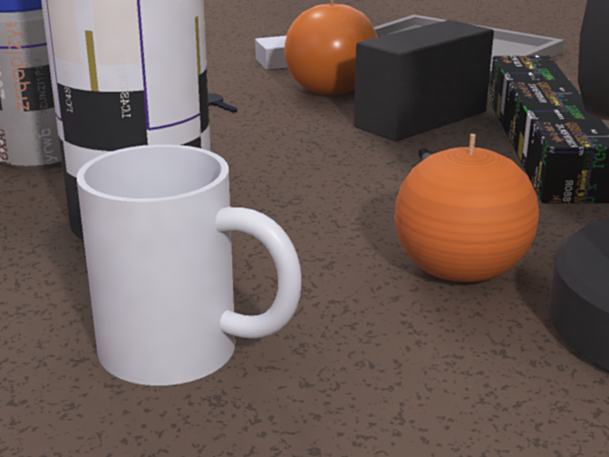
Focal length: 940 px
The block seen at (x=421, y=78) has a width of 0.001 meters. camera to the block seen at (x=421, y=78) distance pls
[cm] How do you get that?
0.001 meters can't be right, so I'll go by the picture.
Physical size ~ 7.5 cm
Opposite edges: (412, 29), (435, 128)
Size in the image = sqrt((435 - 412)**2 + (128 - 29)**2) = 102 px
Depth = focal length * physical size / size in the image = 940 * 7.5 / 102 = 69.1 cm
